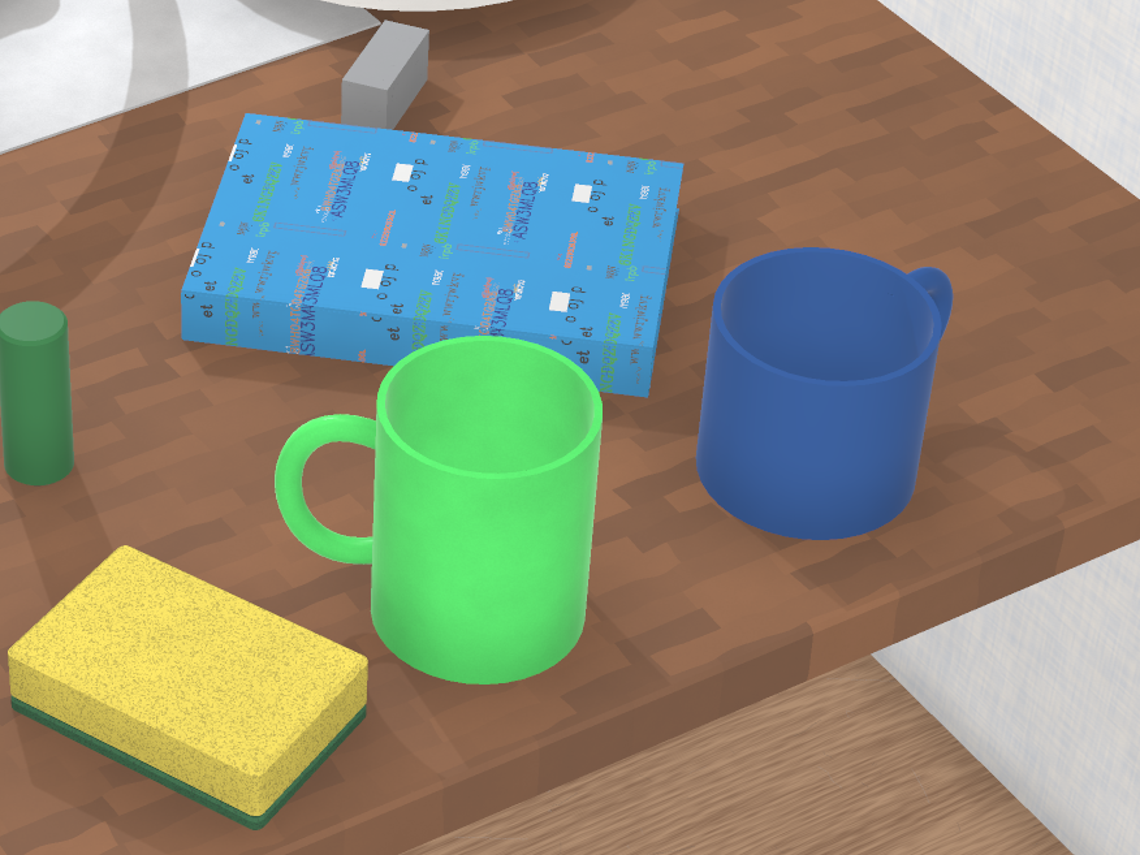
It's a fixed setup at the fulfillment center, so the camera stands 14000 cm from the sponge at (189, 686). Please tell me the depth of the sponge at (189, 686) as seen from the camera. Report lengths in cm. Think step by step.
14000 cm can't be right, so I'll go by the picture.
Actual size ~ 7.4 cm
Edges: (142, 773), (231, 595)
Apparent size = sqrt((231 - 142)**2 + (773 - 595)**2) = 199 px
Focal length ~ 3180 px
Distance = focal length * actual size / apparent size = 3180 * 7.4 / 199 = 118.3 cm
